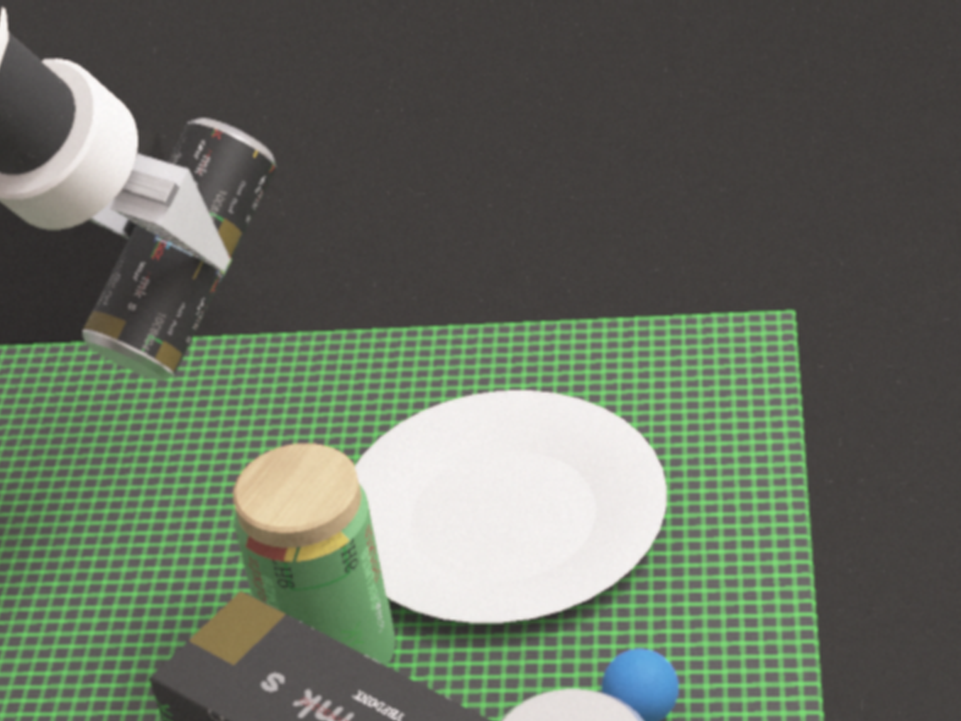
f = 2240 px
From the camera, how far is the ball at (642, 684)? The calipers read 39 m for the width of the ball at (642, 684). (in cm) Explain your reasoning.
39 m can't be right, so I'll go by the picture.
Real size ≈ 3.9 cm
Edge pixels: (612, 660), (674, 705)
Size in the image = √((674 − 612)² + (705 − 660)²) = 77 px
Depth = focal length × real size ÷ size in the image = 2240 × 3.9 ÷ 77 = 113.5 cm
